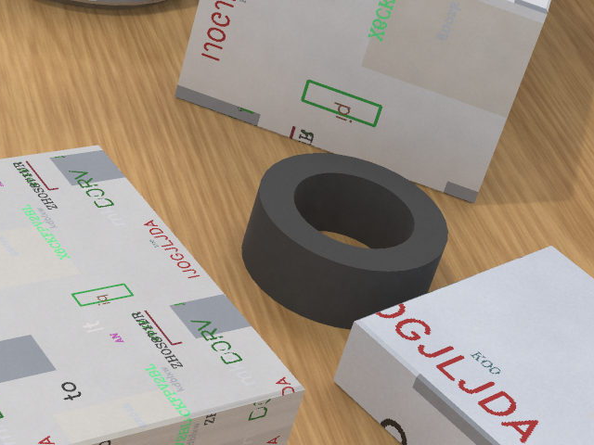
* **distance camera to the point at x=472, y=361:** 16 inches.
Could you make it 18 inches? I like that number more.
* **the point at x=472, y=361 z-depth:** 16 inches.
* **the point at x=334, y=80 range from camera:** 19 inches.
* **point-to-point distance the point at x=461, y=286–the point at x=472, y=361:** 1 inch.
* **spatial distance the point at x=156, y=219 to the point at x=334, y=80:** 4 inches.
